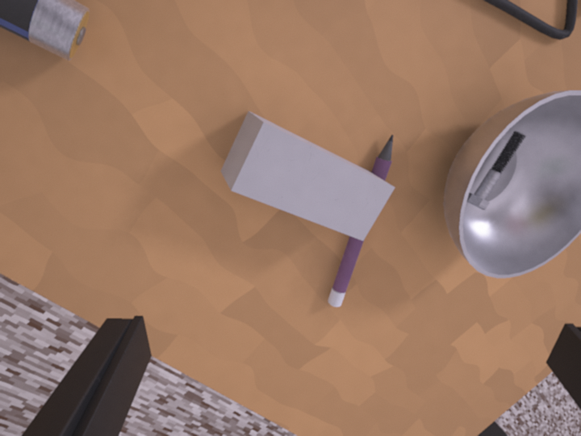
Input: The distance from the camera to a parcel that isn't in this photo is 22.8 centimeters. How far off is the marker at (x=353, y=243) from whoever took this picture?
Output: 29 centimeters
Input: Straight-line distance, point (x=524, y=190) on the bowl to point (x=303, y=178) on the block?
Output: 22.3 centimeters
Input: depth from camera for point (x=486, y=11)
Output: 25.6 centimeters
